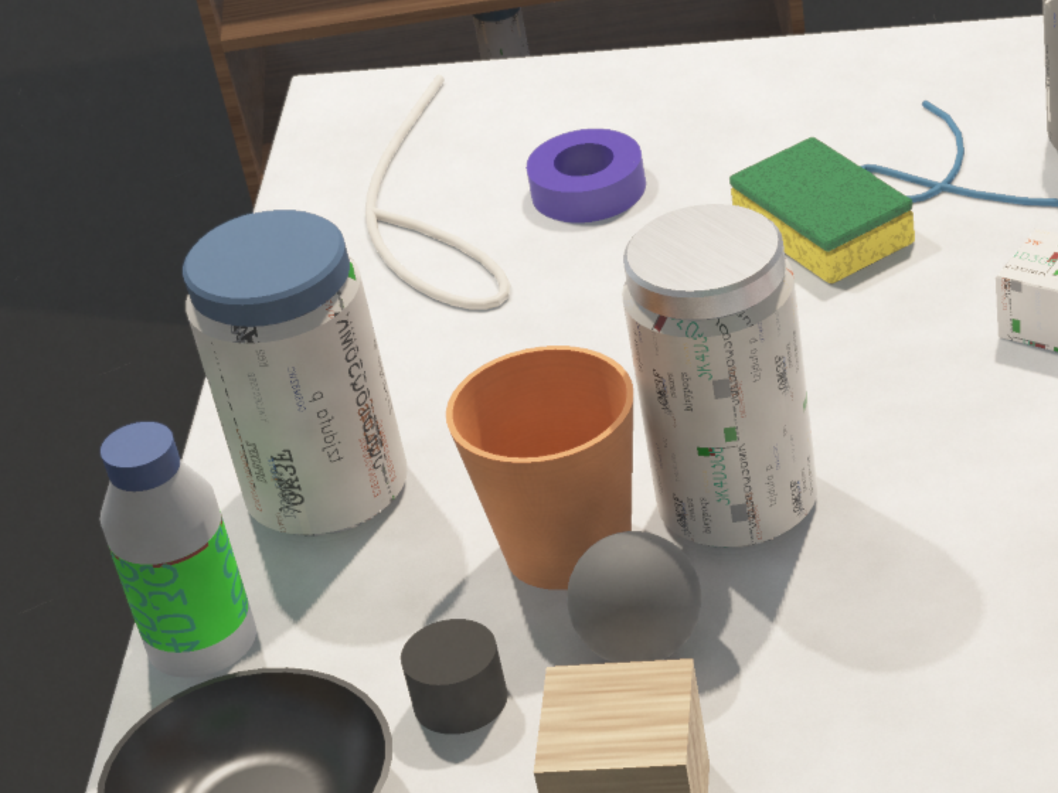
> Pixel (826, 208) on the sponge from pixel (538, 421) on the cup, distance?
226 millimetres
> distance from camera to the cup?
1170 millimetres
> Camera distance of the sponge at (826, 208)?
1310 millimetres
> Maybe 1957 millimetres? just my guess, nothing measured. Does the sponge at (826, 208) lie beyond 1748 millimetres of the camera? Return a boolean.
false
